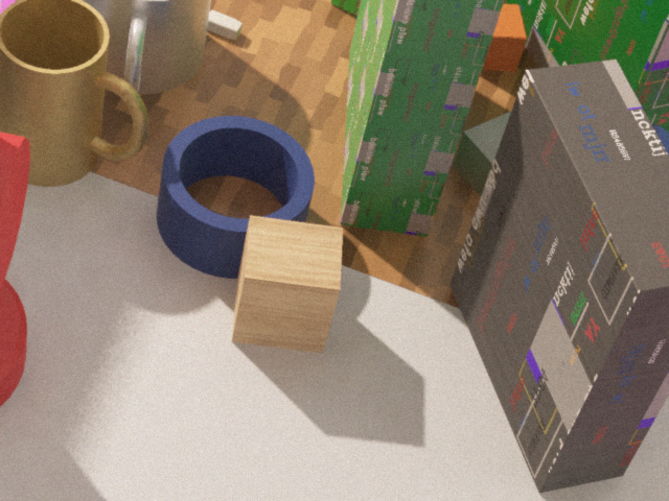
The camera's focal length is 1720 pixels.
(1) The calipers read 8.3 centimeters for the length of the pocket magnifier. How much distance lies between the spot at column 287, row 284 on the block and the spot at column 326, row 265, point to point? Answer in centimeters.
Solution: 2.8 cm
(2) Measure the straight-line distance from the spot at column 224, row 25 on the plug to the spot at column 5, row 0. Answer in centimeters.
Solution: 129 cm
